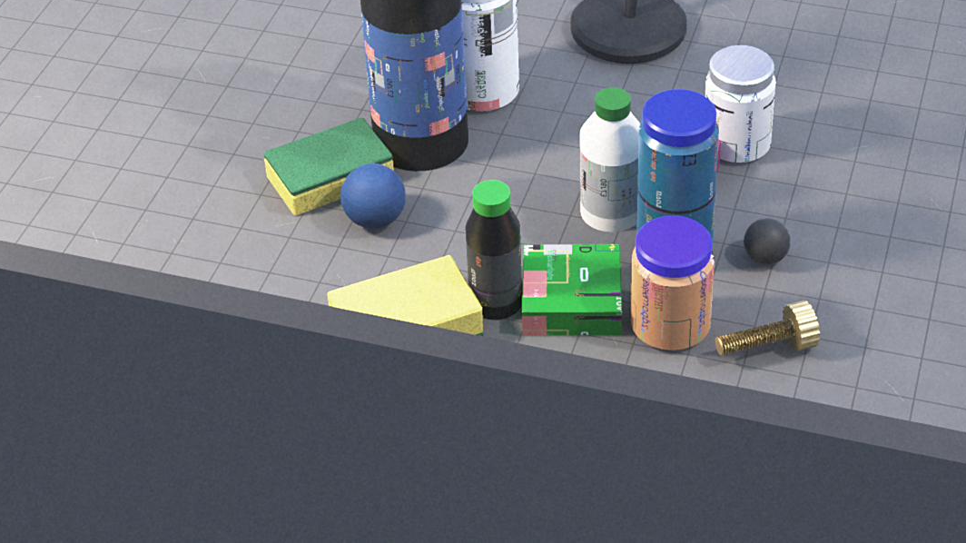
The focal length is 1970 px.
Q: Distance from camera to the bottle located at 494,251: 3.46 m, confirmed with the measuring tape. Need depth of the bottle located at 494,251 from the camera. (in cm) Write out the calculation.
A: Depth = 346.0 cm, as given
No estimate is needed, so the answer is 346.0 cm.
